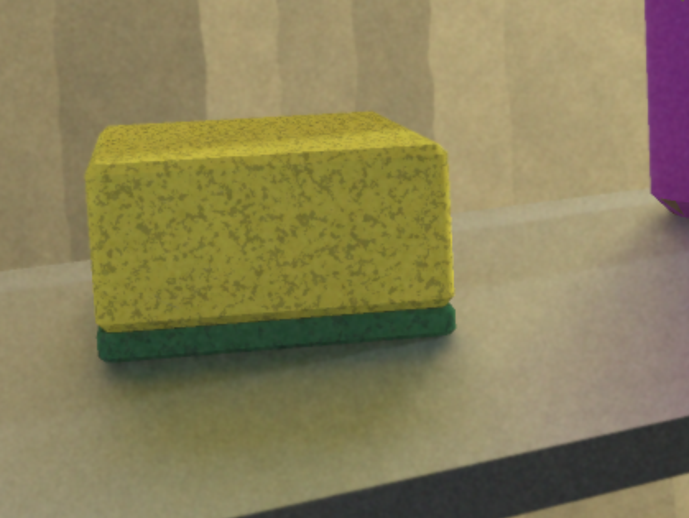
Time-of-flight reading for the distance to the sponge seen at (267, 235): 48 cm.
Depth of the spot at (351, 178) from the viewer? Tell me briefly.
Depth: 48 cm.
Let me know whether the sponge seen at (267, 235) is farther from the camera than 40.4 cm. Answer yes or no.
Yes
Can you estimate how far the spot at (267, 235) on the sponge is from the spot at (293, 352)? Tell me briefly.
Straight line: 3.3 cm.
